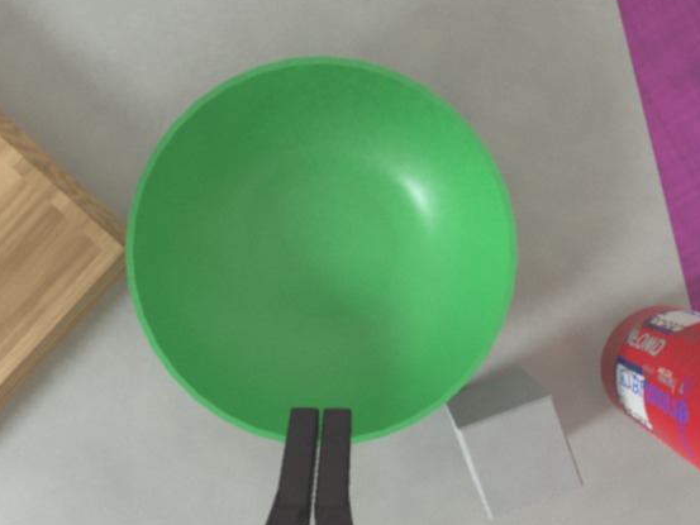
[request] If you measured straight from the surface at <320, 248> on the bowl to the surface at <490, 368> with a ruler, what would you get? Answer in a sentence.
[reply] In the real scene, the surface at <320, 248> on the bowl and the surface at <490, 368> are separated by 105 mm, point to point.
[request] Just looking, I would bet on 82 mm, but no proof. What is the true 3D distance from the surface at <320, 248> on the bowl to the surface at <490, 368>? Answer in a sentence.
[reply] The distance from the surface at <320, 248> on the bowl to the surface at <490, 368> is 105 mm.
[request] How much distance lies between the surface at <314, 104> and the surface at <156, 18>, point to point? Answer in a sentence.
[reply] In the real scene, the surface at <314, 104> and the surface at <156, 18> are separated by 95 mm, point to point.
